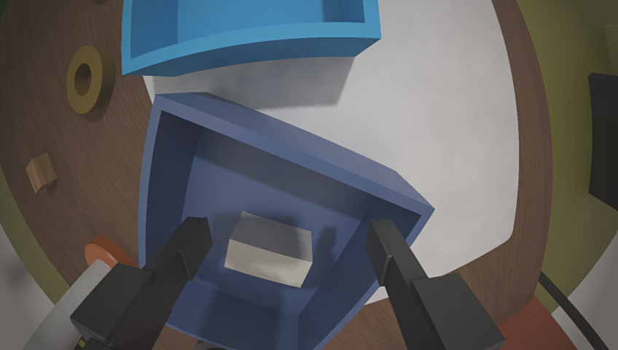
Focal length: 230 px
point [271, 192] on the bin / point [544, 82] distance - 155.1 cm
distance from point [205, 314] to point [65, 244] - 30.4 cm
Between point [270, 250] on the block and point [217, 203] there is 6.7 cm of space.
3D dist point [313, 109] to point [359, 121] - 3.7 cm
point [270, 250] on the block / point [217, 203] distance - 6.7 cm
